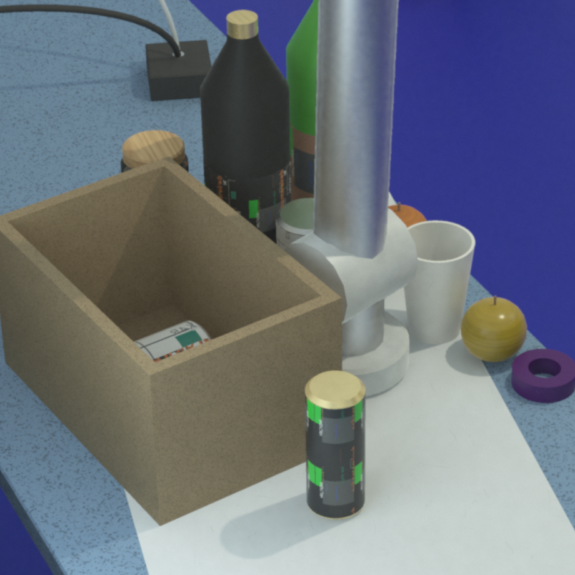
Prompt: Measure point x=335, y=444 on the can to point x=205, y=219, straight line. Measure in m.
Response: About 0.31 meters.

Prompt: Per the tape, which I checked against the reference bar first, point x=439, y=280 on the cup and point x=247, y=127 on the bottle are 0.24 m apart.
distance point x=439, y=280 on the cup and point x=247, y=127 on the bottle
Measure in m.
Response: 0.24 meters.

